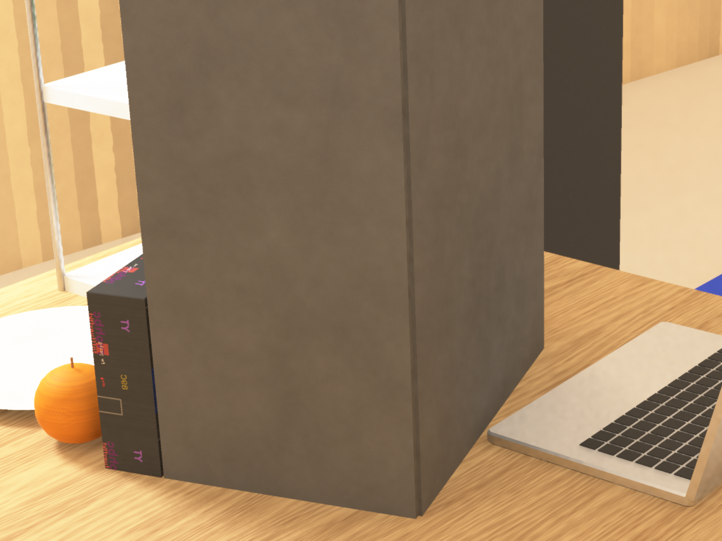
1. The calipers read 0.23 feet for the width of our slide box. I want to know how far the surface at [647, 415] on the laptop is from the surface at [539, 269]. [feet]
Roughly 0.7 feet in a straight line.
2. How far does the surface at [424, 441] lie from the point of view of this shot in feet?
That's 4.6 feet.
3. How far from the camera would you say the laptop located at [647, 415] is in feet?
5.1 feet or so.
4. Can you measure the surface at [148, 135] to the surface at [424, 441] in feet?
Close to 1.1 feet.
